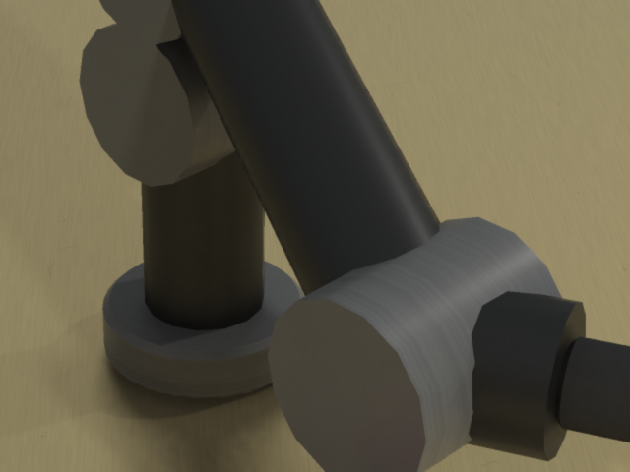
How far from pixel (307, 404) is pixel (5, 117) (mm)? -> Approx. 668 mm.
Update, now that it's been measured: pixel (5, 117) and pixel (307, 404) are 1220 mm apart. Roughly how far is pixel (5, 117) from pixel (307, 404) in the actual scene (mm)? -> 1220 mm.
